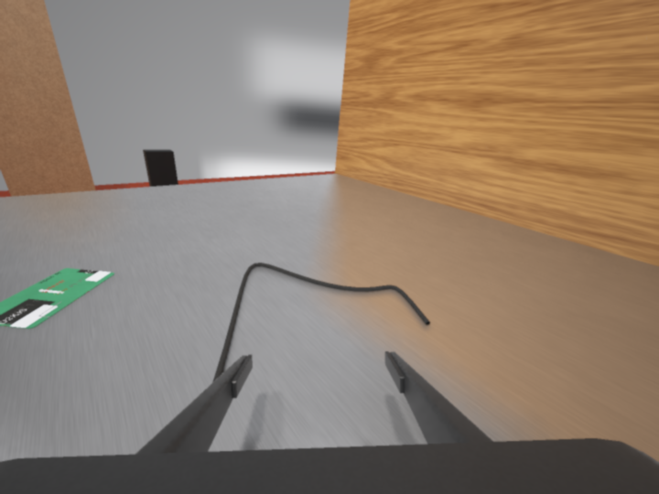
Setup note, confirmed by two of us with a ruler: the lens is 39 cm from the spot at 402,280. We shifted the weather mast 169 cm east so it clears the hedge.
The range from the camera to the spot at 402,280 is 39 cm.
